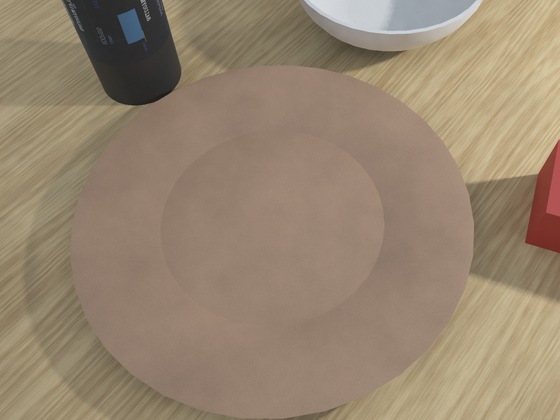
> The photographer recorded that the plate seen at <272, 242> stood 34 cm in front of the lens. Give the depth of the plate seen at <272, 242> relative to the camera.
34 cm.
